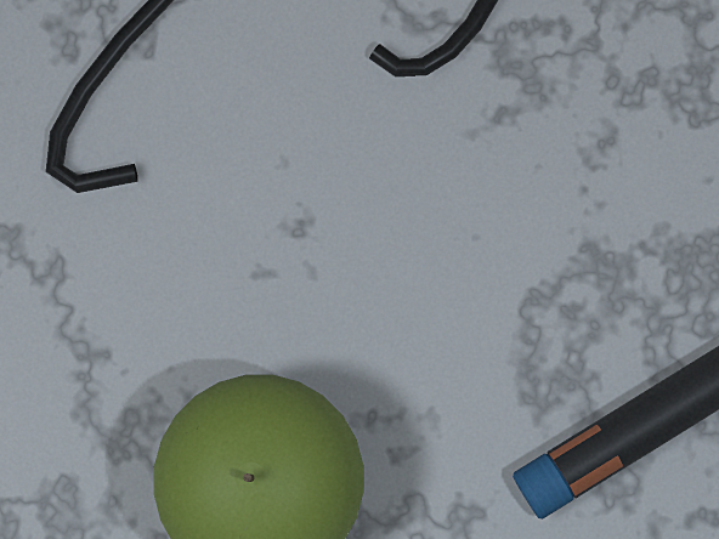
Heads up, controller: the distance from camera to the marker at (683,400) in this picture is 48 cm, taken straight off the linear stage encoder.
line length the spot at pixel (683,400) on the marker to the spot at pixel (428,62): 11.2 cm
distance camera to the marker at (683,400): 48 cm
